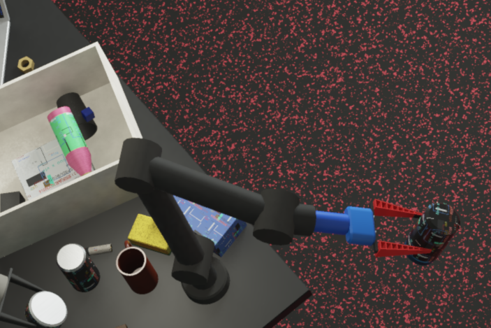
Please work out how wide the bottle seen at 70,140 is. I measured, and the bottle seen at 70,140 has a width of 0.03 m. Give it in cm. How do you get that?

Actual size = 3.0 cm (from the question)
Answer: 3.0 cm
